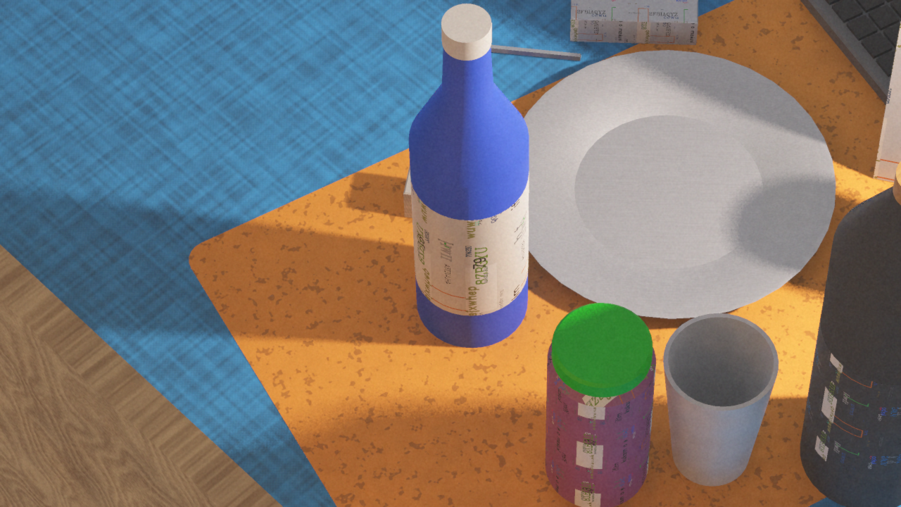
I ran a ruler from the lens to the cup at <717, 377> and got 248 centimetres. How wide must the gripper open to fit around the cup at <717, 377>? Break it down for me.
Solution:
Depth ≈ 248.0 cm (given)
Edge pixels: (667, 404), (770, 394)
Apparent span = sqrt((770 - 667)^2 + (404 - 394)^2) = 103 px
Focal length ≈ 2870 px
Actual span = depth * apparent span / focal length = 248.0 * 103 / 2870 = 8.9 cm
